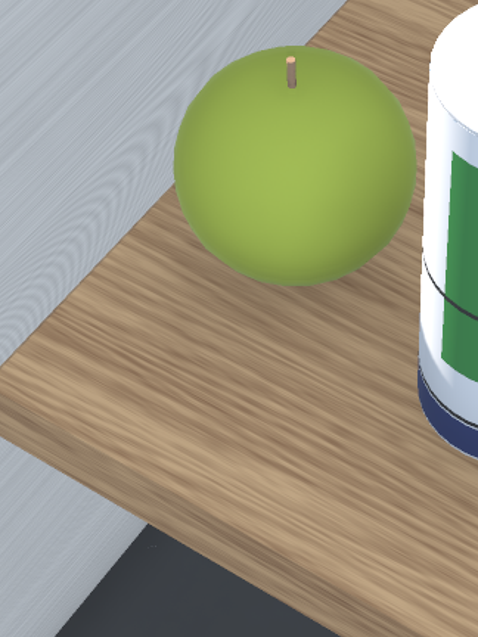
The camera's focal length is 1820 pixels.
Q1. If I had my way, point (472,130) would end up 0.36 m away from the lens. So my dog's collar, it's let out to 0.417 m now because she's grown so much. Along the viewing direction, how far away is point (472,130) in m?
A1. 0.405

